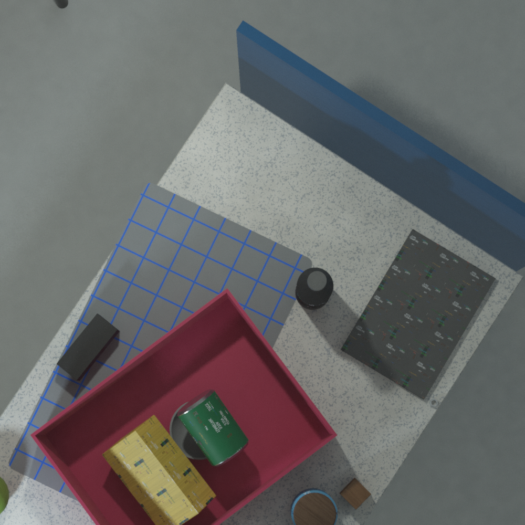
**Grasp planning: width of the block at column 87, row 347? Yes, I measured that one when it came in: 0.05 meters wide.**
It's 0.05 meters, as stated.

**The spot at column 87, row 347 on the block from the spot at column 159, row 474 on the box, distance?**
It comes to 0.27 meters.

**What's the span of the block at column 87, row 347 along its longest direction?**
It's 0.11 meters long.

